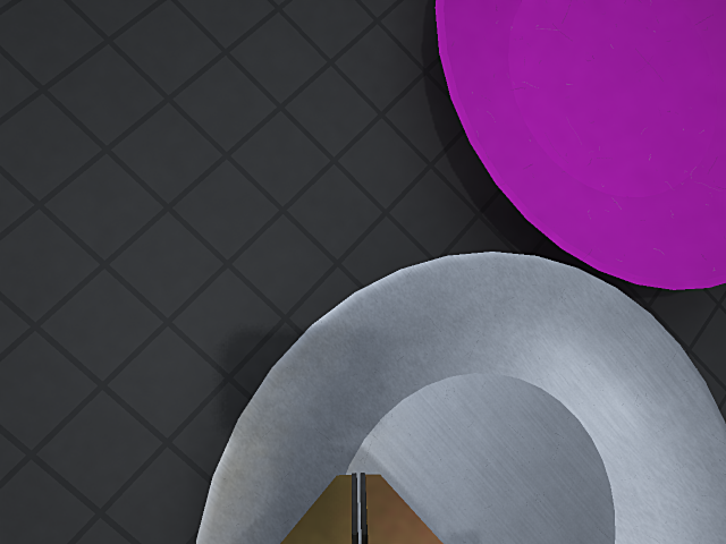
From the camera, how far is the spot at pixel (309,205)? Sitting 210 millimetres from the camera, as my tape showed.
210 millimetres.
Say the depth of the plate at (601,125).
247 millimetres.
